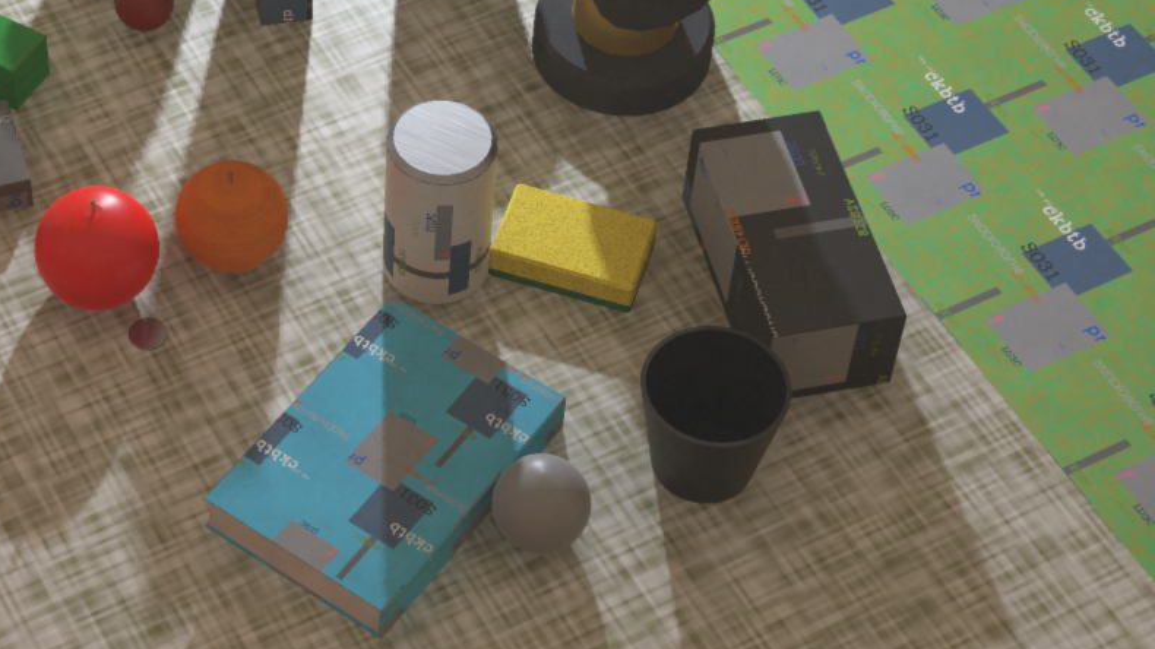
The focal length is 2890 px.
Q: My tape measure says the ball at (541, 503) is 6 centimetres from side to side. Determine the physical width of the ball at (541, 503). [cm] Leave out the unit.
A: 6
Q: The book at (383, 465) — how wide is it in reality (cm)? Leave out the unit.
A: 15
